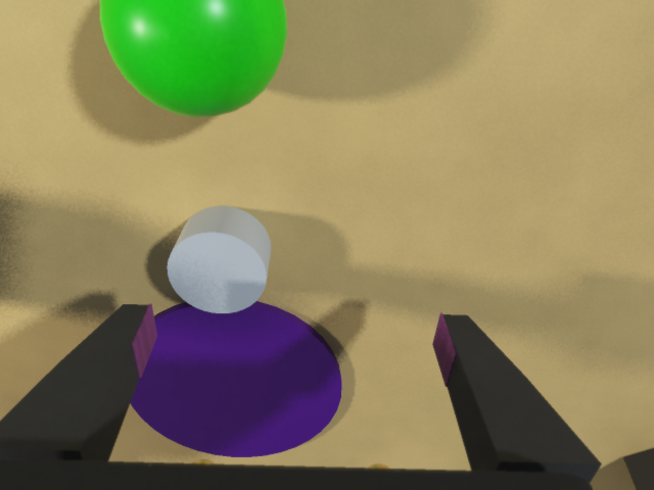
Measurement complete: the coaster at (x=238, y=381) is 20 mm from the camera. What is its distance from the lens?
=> 20 mm can't be right. It looks like about 20 cm.
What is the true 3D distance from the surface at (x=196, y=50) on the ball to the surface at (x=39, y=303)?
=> 13.7 cm.
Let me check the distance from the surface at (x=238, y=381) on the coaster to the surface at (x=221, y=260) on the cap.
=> 7.2 cm.
